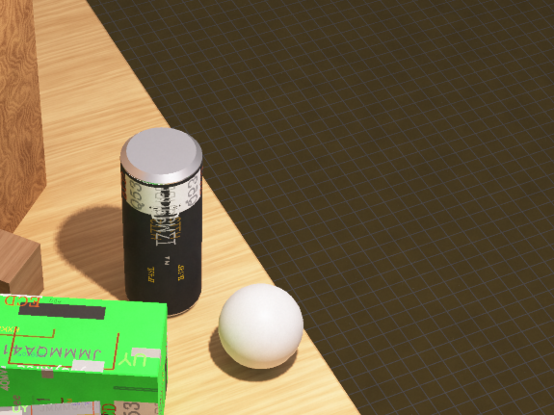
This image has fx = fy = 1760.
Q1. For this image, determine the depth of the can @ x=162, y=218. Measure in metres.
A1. 1.136 meters.

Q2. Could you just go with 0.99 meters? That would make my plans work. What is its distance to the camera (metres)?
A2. 1.136 meters.

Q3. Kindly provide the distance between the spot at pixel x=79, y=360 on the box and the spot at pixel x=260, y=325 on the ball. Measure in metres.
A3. 0.127 meters.

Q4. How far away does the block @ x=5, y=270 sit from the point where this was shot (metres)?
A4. 1.171 meters.

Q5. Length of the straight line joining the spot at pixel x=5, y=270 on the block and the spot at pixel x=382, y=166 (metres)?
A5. 1.54 meters.

